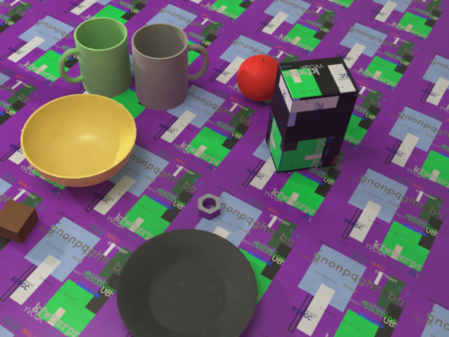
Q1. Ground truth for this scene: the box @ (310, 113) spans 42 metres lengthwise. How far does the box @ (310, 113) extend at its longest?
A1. I think there's been a mix-up: it looks like 0.178 metres, not 42 metres.

